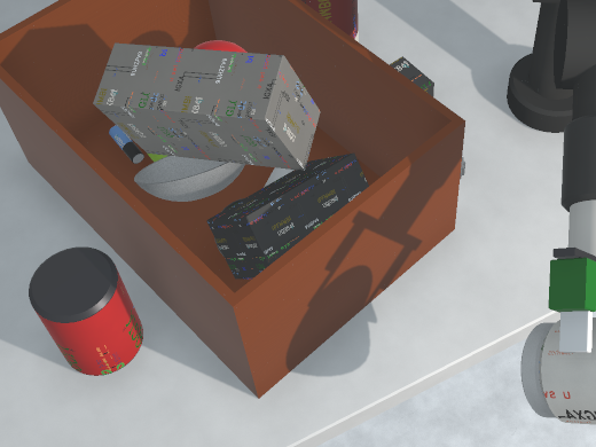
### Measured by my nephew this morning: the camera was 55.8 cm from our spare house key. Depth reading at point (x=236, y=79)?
77.2 cm

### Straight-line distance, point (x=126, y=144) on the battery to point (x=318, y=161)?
23.4 cm

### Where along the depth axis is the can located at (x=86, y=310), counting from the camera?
79.5 cm

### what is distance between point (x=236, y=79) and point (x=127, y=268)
26.5 cm

